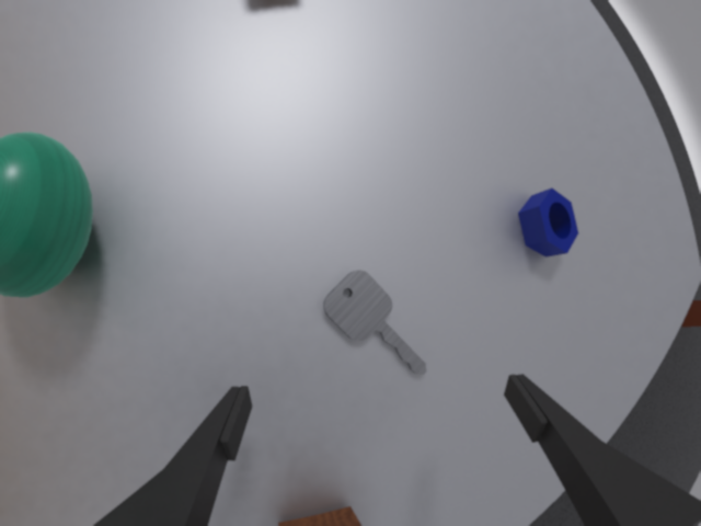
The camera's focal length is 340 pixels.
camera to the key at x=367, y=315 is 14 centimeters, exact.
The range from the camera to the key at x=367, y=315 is 14 centimeters.
